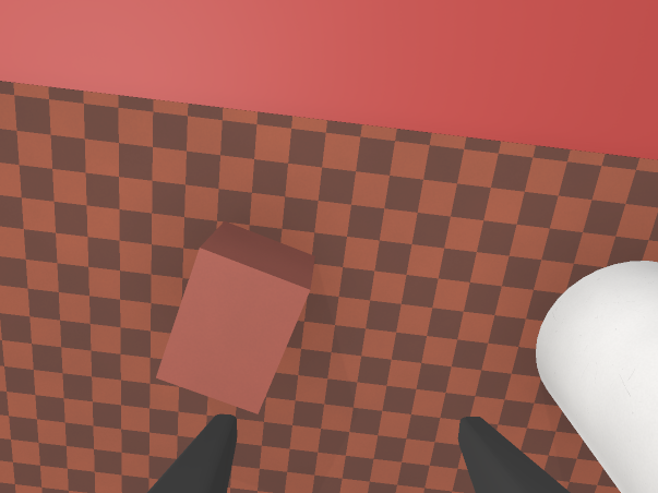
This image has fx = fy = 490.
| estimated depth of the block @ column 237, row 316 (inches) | 6.6 |
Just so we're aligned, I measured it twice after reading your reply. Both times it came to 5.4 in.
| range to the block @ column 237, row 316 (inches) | 5.4 |
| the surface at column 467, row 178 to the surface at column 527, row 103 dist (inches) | 1.1 |
